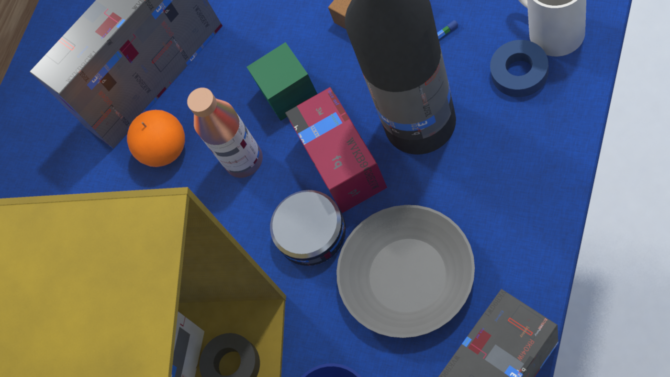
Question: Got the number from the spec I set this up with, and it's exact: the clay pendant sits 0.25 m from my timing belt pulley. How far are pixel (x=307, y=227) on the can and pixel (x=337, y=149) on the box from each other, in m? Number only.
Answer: 0.096

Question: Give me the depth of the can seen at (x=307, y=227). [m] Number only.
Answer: 1.089

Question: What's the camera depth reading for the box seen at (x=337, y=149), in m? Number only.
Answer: 1.08

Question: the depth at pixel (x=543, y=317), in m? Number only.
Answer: 0.949

